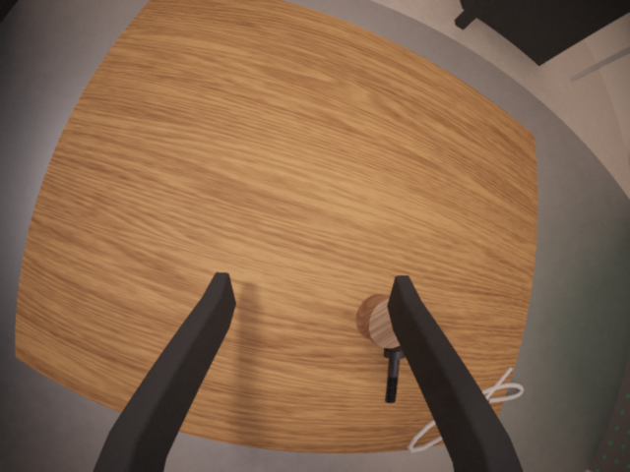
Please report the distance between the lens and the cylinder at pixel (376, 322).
Around 0.16 metres.
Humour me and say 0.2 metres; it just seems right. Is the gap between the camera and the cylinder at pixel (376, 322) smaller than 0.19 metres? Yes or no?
Yes.
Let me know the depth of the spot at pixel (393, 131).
Around 0.2 metres.
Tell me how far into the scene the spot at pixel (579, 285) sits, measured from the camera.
Around 0.26 metres.
